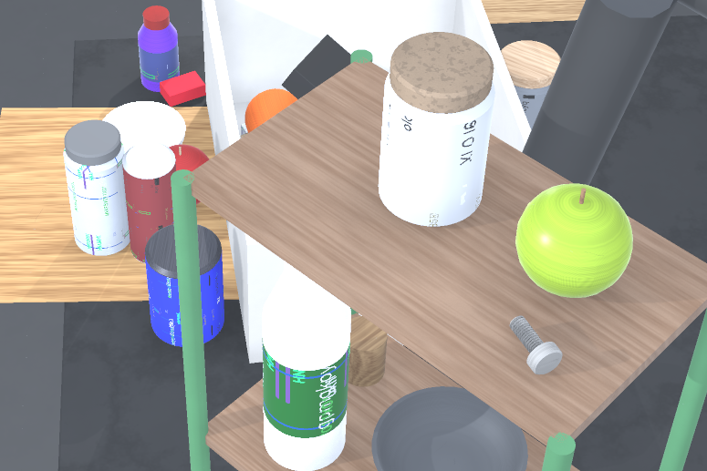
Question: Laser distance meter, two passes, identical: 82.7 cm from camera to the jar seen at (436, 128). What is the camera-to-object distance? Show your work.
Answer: Depth = 82.7 cm (given)
There's nothing to calculate: the depth is 82.7 cm.
